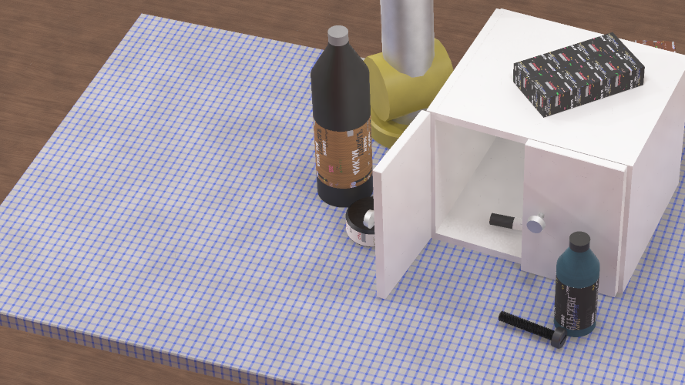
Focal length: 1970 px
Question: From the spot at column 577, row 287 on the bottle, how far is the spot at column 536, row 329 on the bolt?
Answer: 0.1 m

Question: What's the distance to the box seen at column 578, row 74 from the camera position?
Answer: 2.87 m

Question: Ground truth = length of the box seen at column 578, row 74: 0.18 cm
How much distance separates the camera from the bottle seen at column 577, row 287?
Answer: 2.8 m

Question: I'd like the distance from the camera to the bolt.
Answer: 2.85 m

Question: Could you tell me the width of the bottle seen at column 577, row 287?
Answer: 0.06 m

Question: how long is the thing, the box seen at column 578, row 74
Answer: Roughly 0.18 m. The 0.18 cm figure must have the wrong number or unit.

